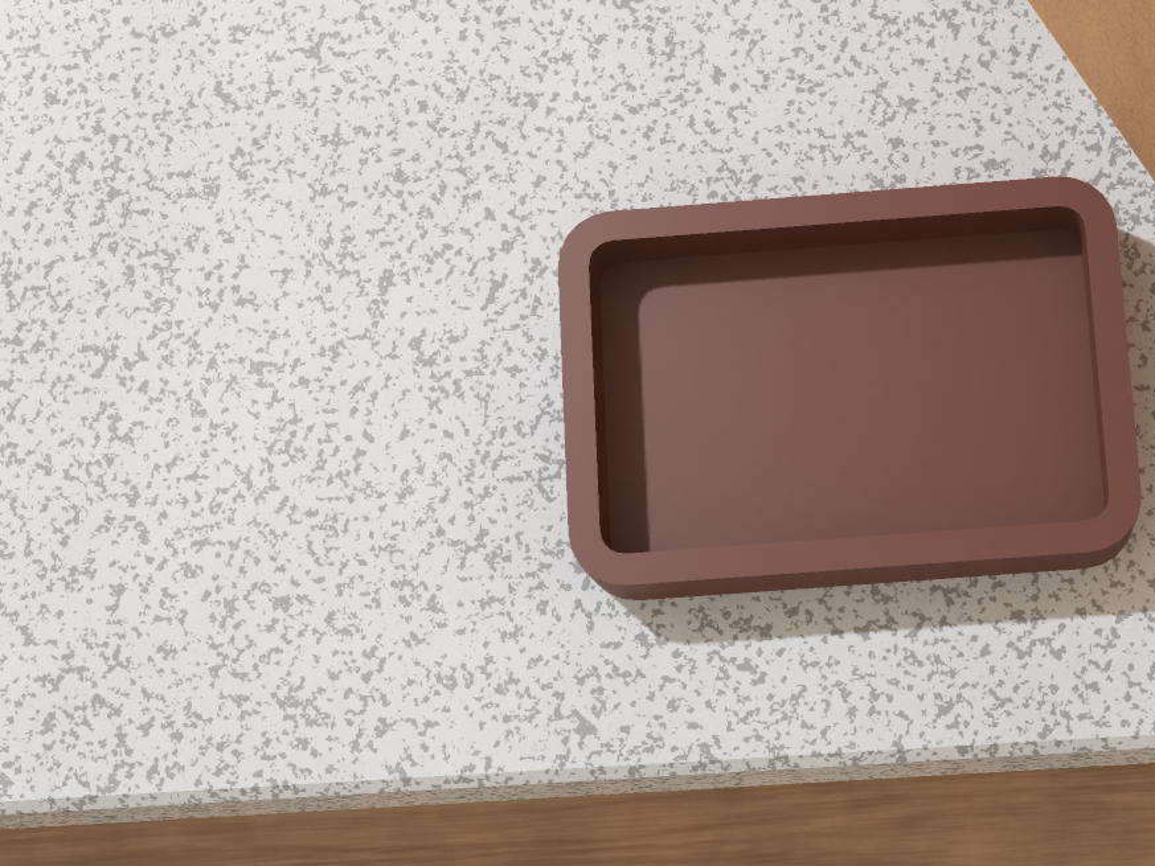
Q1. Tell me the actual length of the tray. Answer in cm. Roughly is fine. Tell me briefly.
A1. It's about 9 cm long.

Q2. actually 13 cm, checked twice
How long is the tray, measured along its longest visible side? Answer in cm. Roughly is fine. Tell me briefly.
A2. I'll go with the given 13 cm.

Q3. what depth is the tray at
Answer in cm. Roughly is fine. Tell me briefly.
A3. 54 cm from the camera.

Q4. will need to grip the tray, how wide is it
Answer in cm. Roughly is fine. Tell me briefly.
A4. 9 cm

